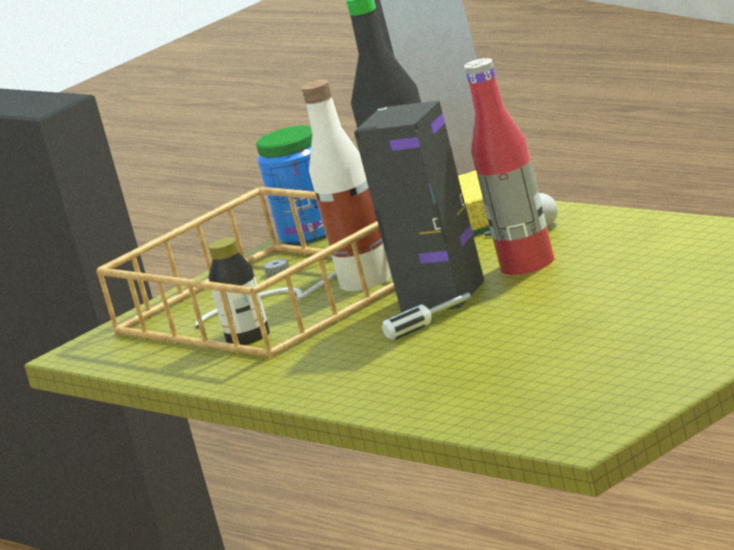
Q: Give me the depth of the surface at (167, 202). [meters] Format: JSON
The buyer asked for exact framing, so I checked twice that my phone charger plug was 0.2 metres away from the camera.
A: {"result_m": 7.4}
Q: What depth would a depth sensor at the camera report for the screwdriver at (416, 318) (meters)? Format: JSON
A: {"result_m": 3.3}
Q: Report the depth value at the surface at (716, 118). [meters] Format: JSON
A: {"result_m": 7}
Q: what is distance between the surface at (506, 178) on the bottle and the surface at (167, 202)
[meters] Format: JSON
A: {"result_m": 4.1}
